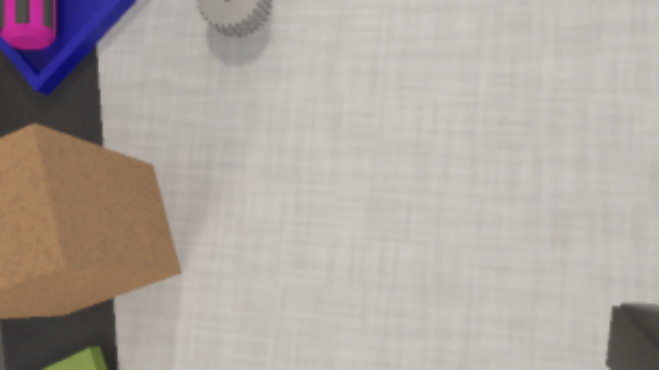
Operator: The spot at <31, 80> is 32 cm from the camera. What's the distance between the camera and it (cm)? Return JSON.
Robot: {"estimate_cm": 32}
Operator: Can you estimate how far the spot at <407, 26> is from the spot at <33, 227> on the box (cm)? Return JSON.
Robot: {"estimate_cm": 15.7}
